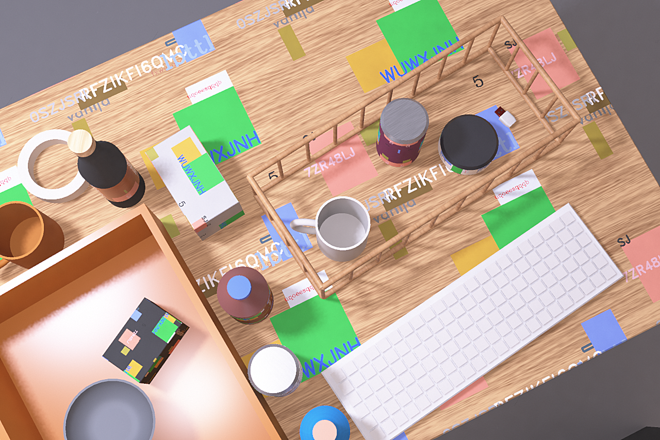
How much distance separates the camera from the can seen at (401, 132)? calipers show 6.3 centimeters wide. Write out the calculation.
Real size ~ 6.3 cm (given)
Edge pixels: (378, 127), (424, 136)
Apparent size = sqrt((424 - 378)**2 + (136 - 127)**2) = 47 px
Focal length ~ 850 px
Depth = focal length * real size / apparent size = 850 * 6.3 / 47 = 113.9 cm
